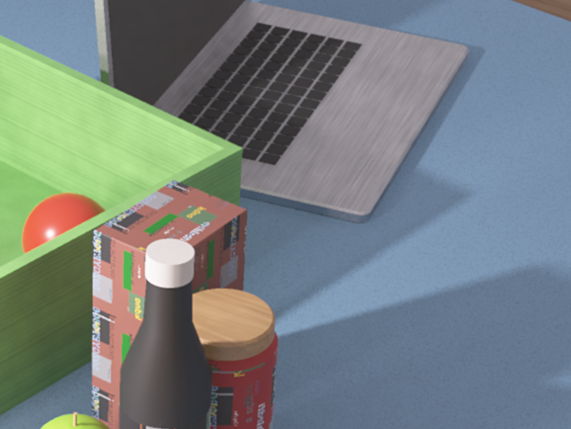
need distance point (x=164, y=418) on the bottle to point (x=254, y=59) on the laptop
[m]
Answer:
The Euclidean distance from point (x=164, y=418) on the bottle to point (x=254, y=59) on the laptop measures 0.73 m.
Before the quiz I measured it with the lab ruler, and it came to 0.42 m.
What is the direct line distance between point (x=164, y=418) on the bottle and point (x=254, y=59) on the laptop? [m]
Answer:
The segment joining point (x=164, y=418) on the bottle and point (x=254, y=59) on the laptop has a length of 0.42 m.
